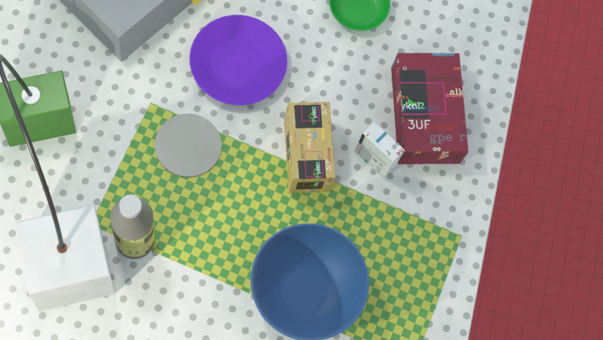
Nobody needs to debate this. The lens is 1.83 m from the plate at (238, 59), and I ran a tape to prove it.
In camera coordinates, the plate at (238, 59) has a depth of 1.83 m.
